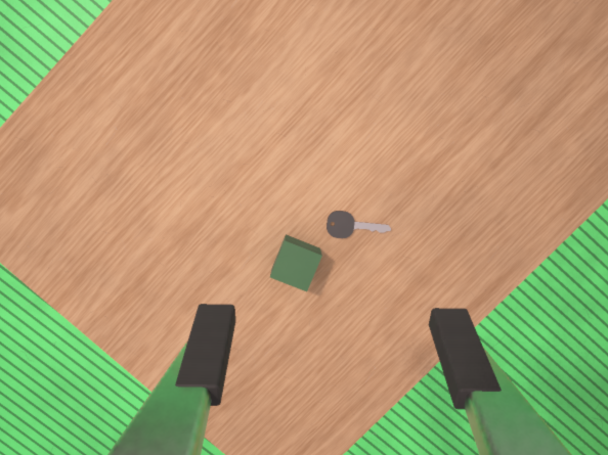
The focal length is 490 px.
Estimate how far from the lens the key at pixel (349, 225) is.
Roughly 431 mm.
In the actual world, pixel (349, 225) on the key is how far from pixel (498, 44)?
Roughly 201 mm.
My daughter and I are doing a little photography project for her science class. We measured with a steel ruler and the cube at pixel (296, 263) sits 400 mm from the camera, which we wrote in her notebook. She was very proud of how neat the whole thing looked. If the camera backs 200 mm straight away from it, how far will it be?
600 mm.
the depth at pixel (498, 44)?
Roughly 409 mm.
